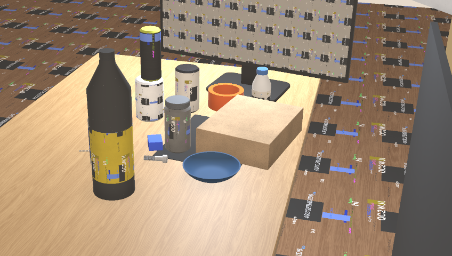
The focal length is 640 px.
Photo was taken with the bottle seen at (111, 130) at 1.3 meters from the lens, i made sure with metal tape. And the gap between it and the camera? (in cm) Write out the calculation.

Depth = 130.0 cm (your figure)
So the depth is 130.0 cm.
